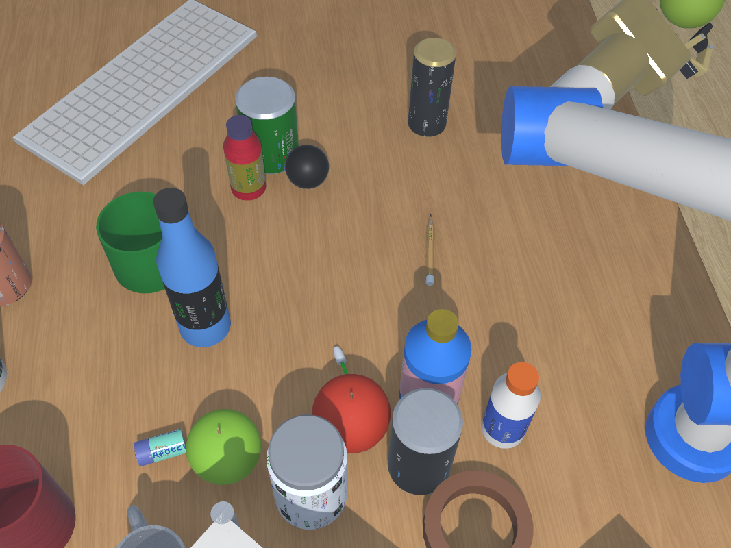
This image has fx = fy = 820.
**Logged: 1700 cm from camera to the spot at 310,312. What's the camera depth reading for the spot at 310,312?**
1700 cm can't be right. It looks like about 96.9 cm.

